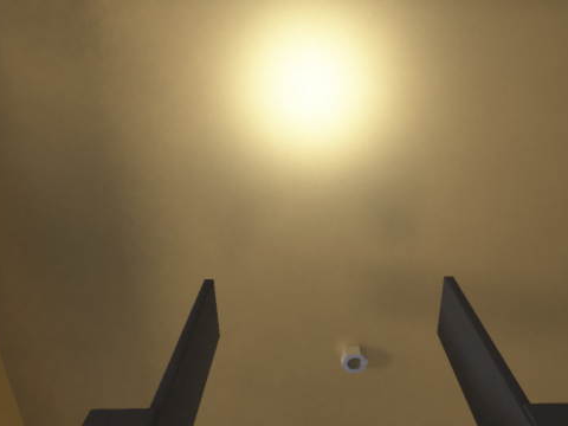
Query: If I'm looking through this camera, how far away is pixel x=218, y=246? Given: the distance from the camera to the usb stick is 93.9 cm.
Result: ~15.9 cm
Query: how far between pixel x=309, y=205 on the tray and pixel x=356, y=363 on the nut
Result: ~7.4 cm
